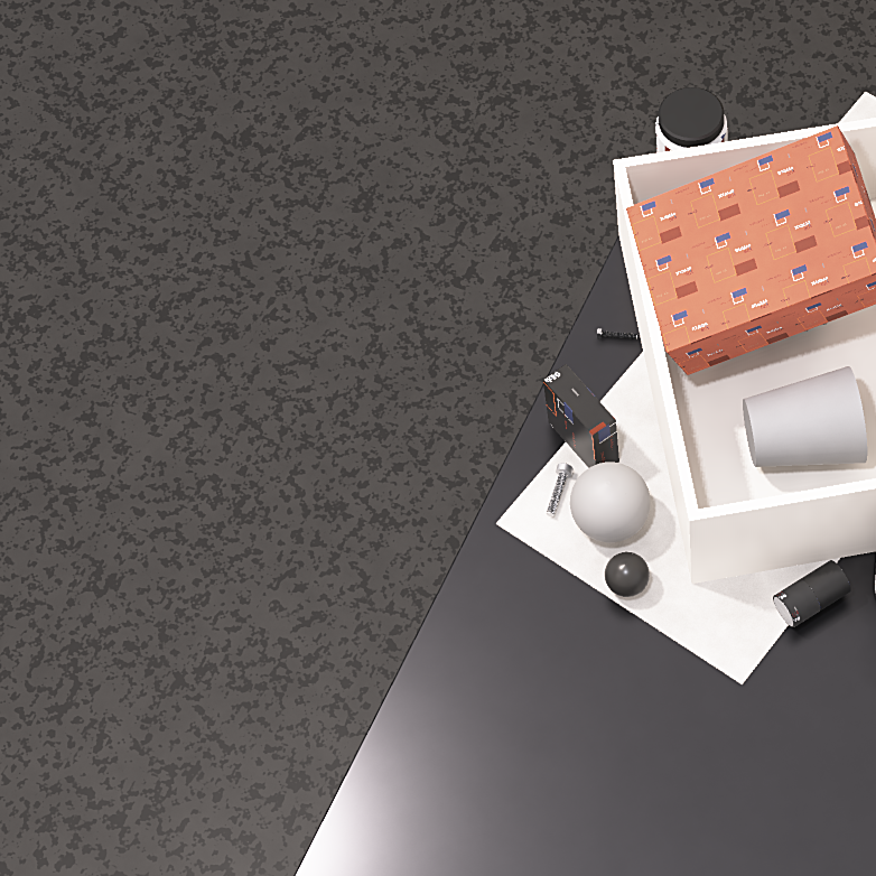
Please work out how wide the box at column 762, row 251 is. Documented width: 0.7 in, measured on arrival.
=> It looks closer to 0.7 feet, so I'd double-check that 0.7 in.
